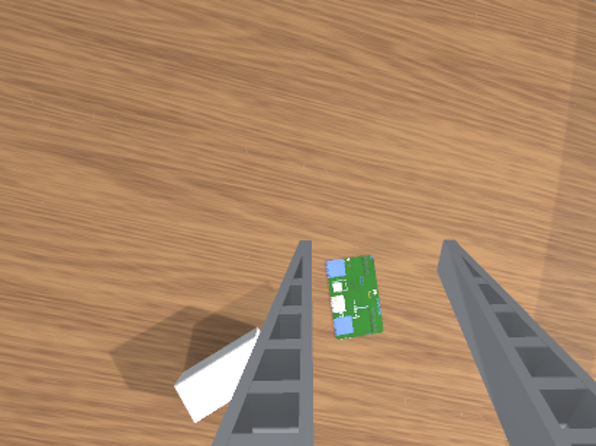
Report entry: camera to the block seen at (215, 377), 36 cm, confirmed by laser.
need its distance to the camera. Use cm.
36
